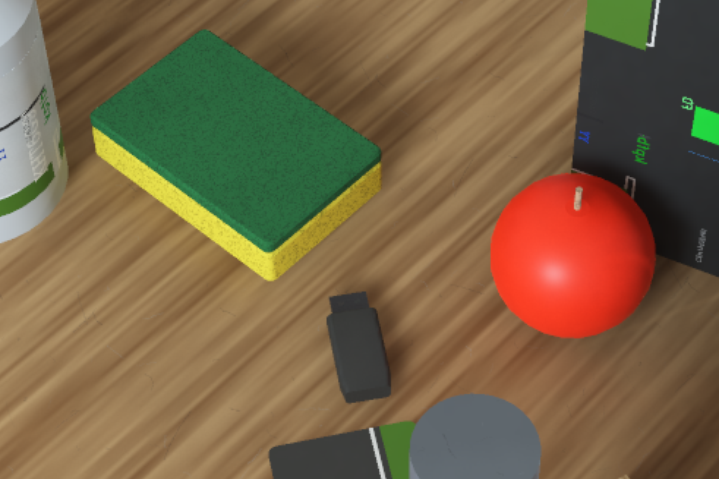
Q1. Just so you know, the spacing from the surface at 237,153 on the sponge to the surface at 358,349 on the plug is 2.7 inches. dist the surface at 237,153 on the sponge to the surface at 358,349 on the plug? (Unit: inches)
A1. 2.7 inches

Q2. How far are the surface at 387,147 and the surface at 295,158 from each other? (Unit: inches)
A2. 1.4 inches

